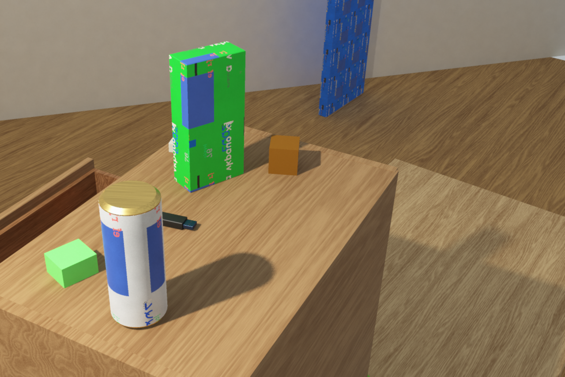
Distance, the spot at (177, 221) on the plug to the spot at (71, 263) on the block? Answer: 13.5 cm
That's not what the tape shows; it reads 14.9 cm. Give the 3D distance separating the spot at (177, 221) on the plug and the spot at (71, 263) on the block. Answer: 14.9 cm
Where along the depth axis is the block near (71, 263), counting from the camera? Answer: 76.8 cm
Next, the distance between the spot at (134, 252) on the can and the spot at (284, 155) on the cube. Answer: 36.2 cm
